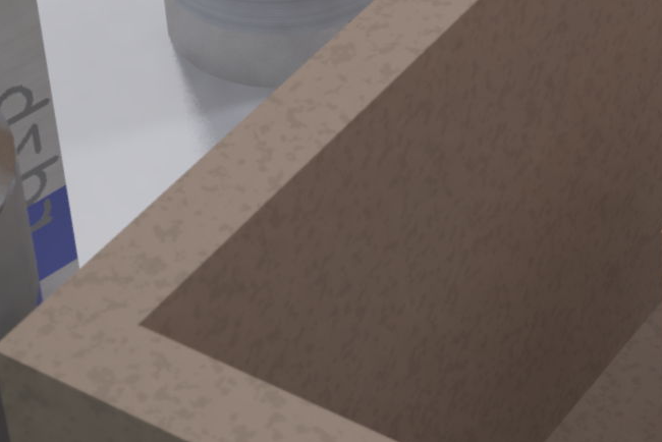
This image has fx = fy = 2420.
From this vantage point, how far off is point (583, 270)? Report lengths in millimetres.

448 mm

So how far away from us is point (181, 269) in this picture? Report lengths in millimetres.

329 mm

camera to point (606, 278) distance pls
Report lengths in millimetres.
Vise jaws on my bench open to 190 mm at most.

460 mm

